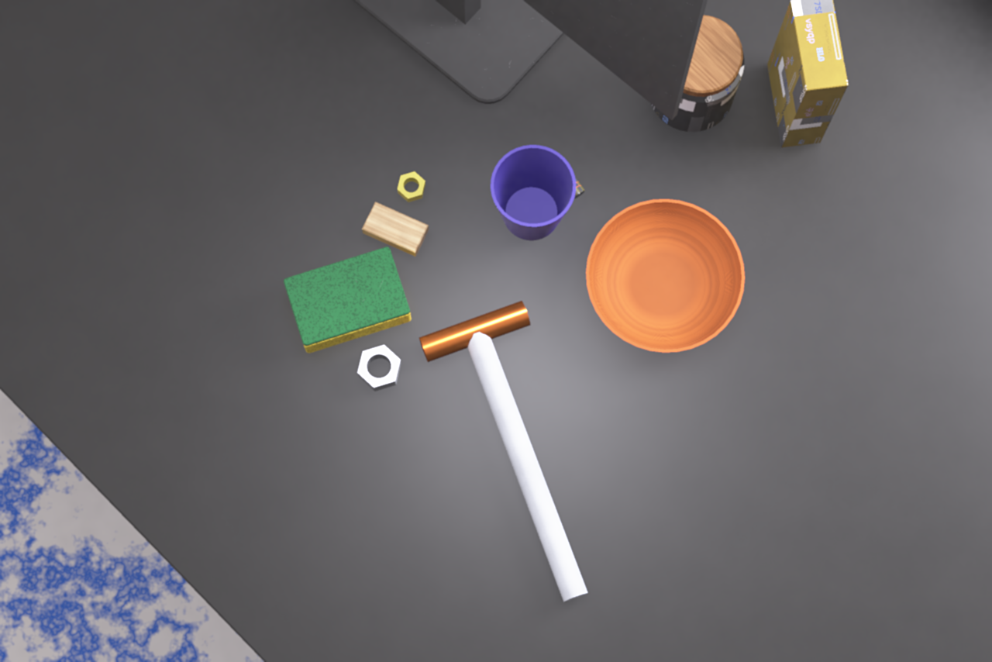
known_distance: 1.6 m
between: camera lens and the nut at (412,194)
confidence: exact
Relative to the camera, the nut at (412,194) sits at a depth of 1.6 m.
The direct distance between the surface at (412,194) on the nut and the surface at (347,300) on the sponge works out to 0.1 m.
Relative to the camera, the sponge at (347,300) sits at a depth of 1.56 m.
